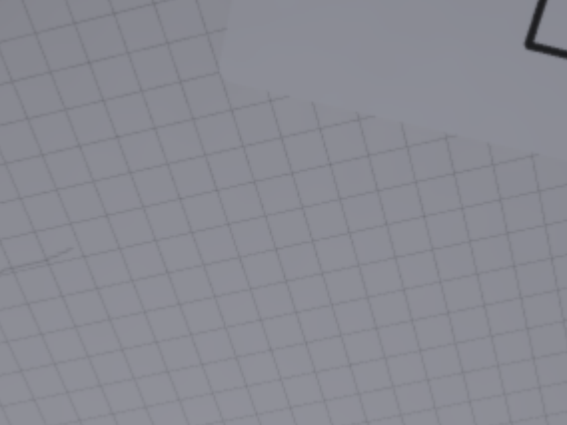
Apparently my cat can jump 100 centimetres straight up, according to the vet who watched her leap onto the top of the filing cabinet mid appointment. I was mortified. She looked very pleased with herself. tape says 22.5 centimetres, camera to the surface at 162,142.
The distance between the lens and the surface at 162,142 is 22.5 centimetres.
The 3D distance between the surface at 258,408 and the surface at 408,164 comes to 6.9 centimetres.
